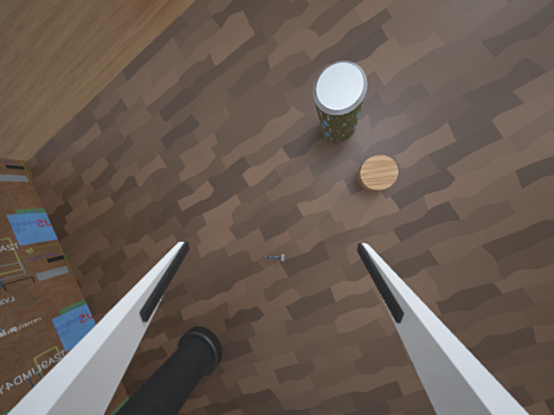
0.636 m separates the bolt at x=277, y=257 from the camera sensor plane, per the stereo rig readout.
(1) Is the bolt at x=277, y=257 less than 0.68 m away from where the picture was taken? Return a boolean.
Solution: true
